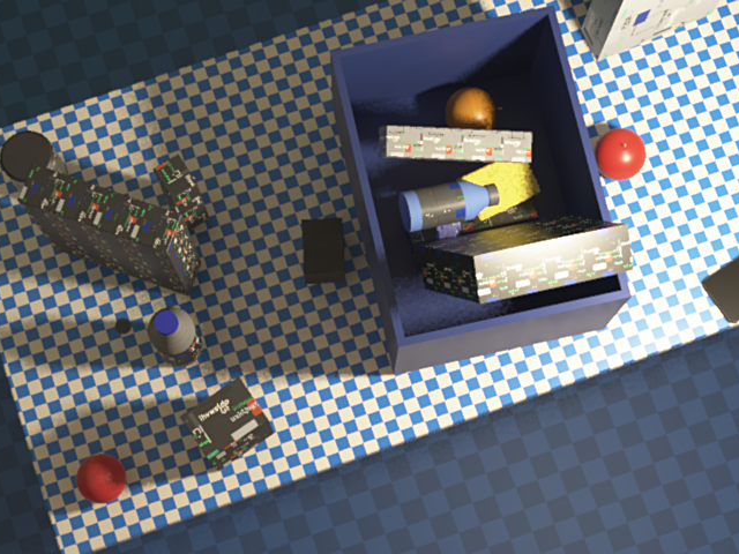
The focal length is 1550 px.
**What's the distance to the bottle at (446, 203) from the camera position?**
6.5 feet

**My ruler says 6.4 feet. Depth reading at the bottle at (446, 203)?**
6.4 feet

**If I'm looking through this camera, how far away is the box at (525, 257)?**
6 feet

